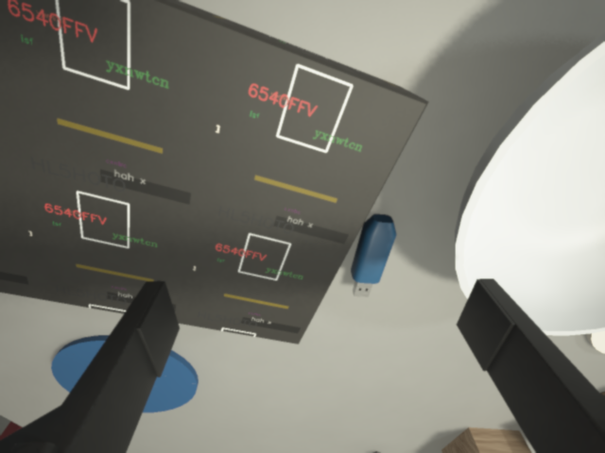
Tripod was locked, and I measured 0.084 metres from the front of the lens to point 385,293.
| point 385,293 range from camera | 0.084 metres |
